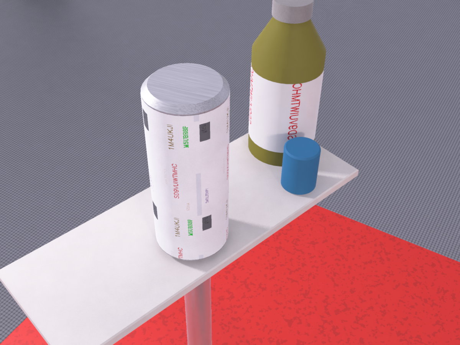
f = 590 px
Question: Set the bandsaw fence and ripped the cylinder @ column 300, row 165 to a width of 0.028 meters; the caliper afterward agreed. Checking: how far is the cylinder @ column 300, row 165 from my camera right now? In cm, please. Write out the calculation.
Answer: Real size ≈ 2.8 cm, as given
Edge pixels: (282, 164), (318, 167)
Apparent size = √((318 - 282)² + (167 - 164)²) = 36 px
Depth = focal length · real size / apparent size = 590 · 2.8 / 36 = 45.9 cm
